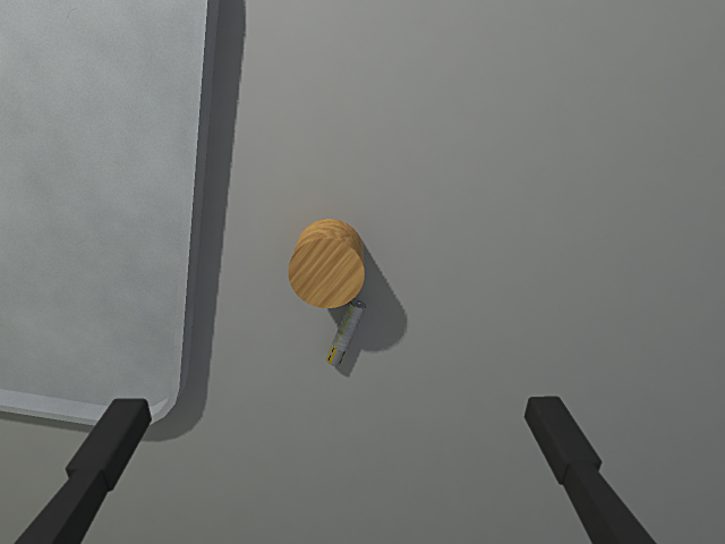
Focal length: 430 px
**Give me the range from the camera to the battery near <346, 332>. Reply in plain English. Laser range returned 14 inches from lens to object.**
Based on your figure, 14 inches.

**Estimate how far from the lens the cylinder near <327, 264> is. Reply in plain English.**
Depth: 11.7 inches.

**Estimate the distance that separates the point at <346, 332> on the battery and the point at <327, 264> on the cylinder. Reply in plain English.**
It comes to 3.2 inches.

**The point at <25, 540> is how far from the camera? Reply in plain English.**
That's 4.1 inches.

